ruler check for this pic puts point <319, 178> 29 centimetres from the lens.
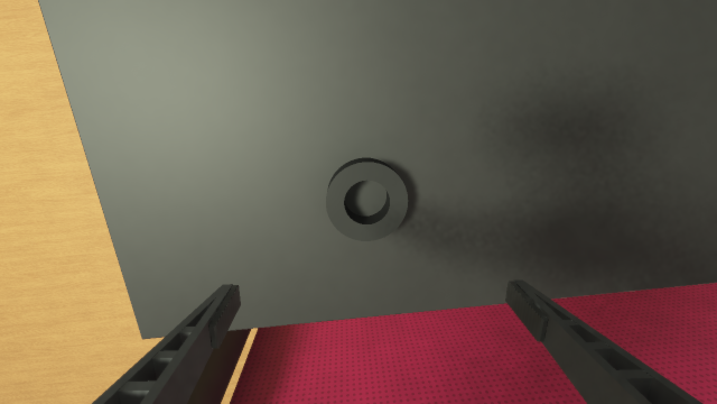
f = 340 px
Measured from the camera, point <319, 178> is 29 centimetres away.
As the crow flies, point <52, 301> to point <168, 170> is 177.8 centimetres.
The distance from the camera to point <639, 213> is 31.2 centimetres.
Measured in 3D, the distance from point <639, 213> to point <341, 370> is 49.1 centimetres.
